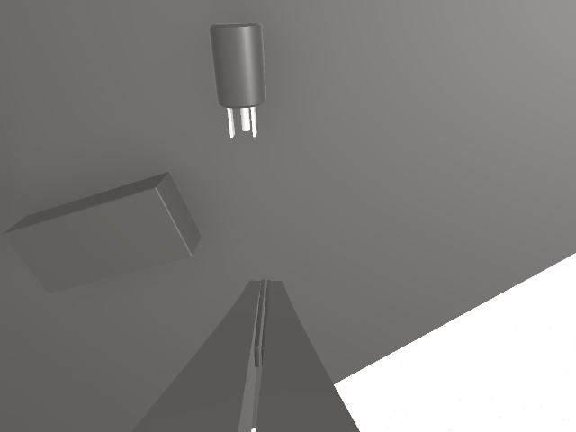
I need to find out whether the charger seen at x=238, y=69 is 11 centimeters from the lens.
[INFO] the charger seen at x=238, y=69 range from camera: 19 centimeters.
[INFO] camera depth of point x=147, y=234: 24 centimeters.
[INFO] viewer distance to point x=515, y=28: 20 centimeters.
